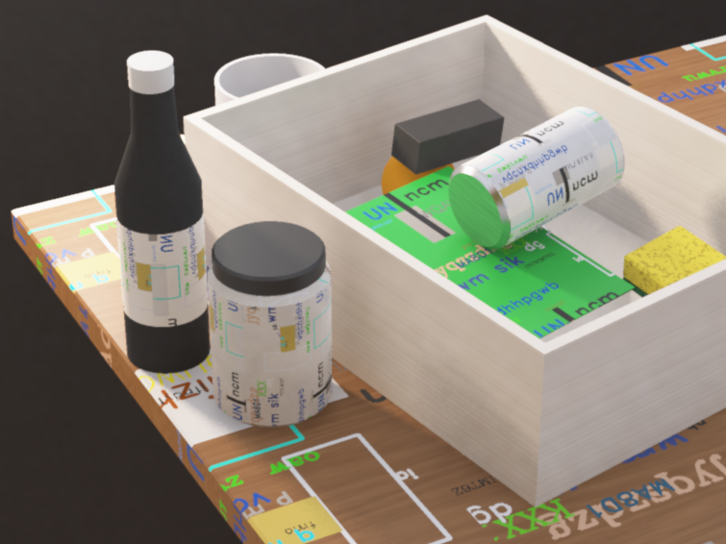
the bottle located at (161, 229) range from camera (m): 1.3
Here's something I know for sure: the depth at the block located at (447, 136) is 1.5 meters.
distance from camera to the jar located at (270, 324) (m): 1.3
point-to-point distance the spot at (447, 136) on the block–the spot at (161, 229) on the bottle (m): 0.3
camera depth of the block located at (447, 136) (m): 1.5
